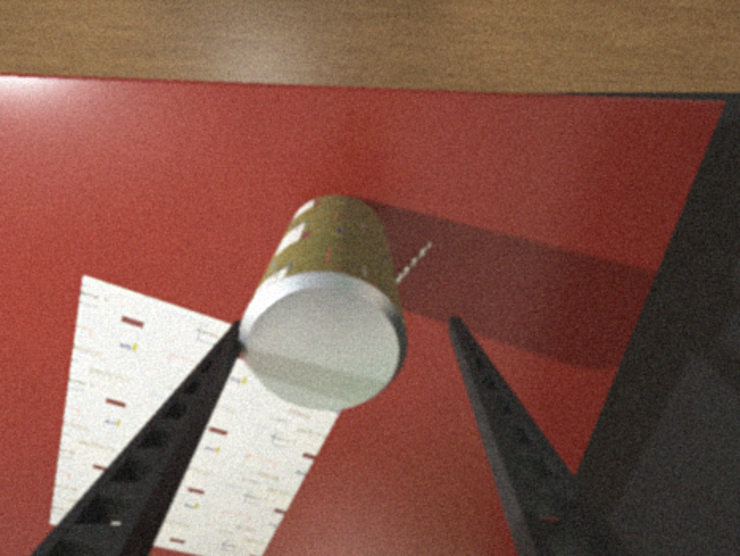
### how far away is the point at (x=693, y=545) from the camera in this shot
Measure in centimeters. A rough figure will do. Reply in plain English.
The depth at the point at (x=693, y=545) is 41 centimeters.

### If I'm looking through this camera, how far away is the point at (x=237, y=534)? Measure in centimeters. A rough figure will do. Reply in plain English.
The camera is separated from the point at (x=237, y=534) by 39 centimeters.

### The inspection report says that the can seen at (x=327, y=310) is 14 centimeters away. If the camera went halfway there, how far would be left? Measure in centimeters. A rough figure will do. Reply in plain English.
It works out to 7 centimeters.

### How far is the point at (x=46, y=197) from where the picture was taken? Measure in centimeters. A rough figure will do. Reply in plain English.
The camera sees the point at (x=46, y=197) at a depth of 24 centimeters.

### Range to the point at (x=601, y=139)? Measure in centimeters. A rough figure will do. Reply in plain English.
The point at (x=601, y=139) has a depth from the camera of 24 centimeters.

